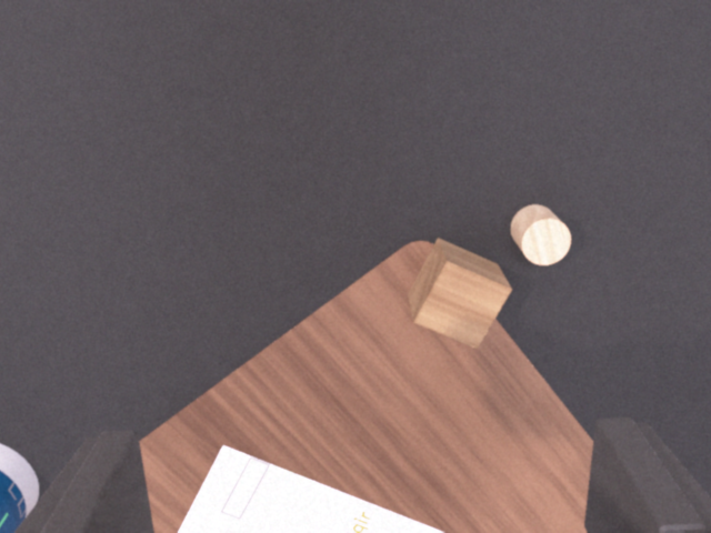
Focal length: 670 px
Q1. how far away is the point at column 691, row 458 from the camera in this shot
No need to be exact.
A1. around 35 cm

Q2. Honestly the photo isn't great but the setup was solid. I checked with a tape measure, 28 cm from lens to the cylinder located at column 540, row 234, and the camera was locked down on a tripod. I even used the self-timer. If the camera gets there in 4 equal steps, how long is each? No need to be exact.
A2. 7 cm

